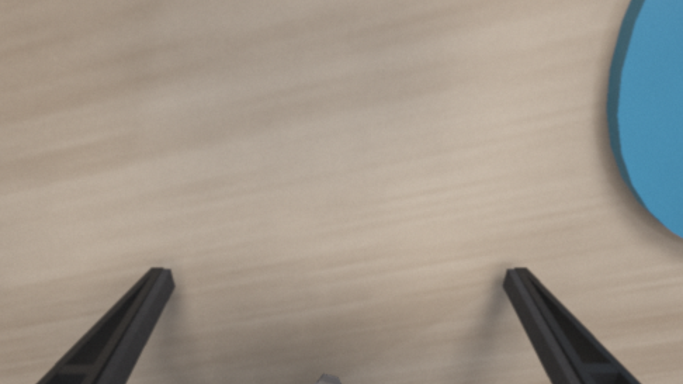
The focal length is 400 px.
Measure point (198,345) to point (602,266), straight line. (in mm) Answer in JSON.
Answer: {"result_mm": 110}
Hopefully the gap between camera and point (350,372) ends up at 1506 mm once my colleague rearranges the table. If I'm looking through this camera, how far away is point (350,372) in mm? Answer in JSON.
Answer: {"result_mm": 120}
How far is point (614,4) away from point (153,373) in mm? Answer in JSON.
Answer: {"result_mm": 148}
